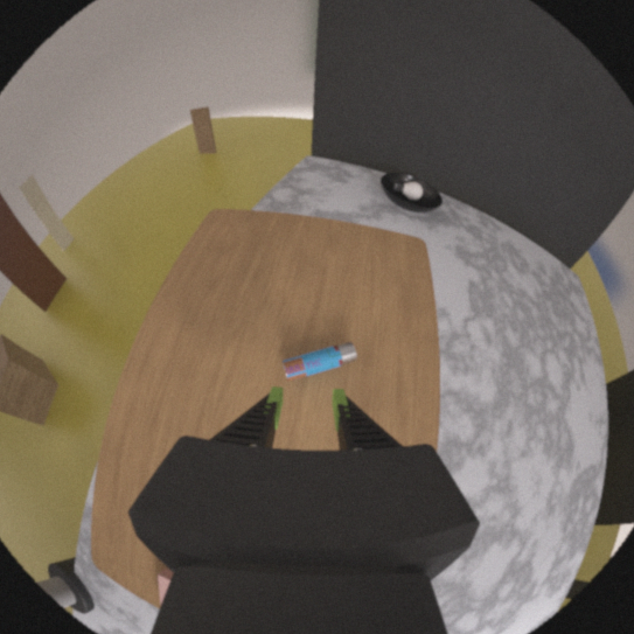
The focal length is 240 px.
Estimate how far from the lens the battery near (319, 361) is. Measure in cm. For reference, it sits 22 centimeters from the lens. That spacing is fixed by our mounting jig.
22
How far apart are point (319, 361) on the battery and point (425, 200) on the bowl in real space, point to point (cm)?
38.7
